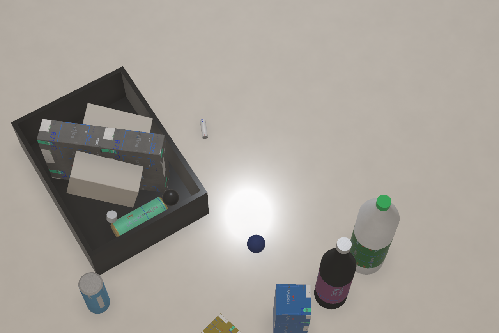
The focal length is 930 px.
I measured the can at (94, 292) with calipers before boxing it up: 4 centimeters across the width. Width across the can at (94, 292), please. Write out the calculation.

True size ≈ 4.0 cm (from the question)
There's nothing to calculate: the width is 4.0 cm.
